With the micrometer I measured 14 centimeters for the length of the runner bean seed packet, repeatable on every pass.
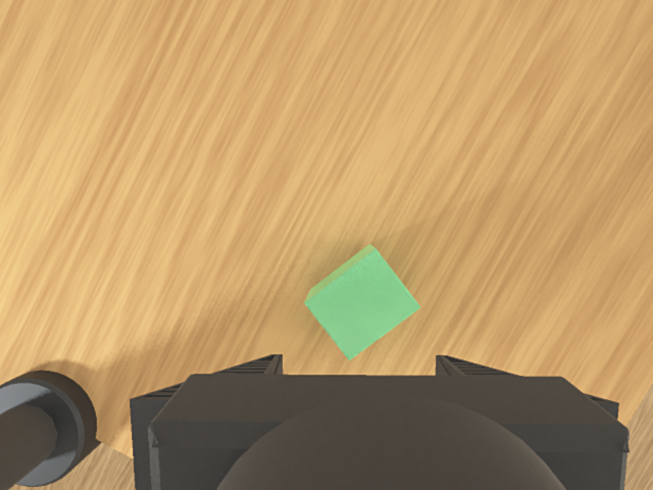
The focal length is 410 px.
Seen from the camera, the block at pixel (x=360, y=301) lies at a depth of 27 centimeters.
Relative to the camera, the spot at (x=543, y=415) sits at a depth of 8 centimeters.
